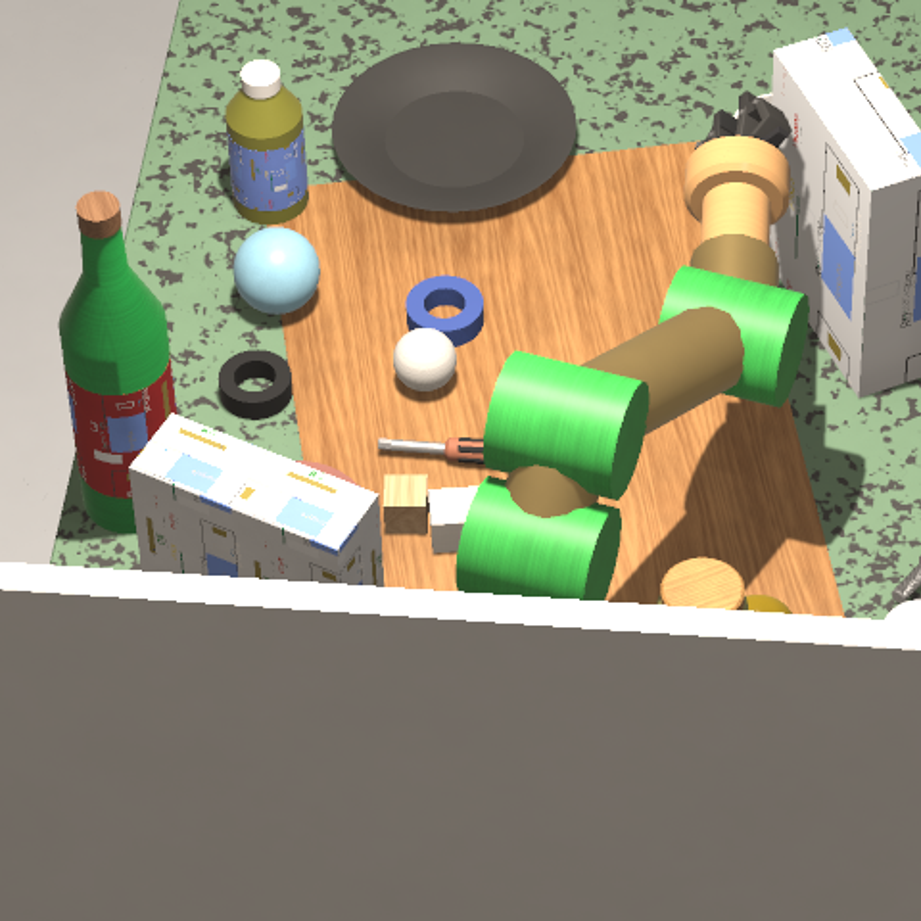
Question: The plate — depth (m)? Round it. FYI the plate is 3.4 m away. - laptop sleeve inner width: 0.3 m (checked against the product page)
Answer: 3.4 m

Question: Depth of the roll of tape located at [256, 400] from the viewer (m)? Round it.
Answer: approx. 3.2 m

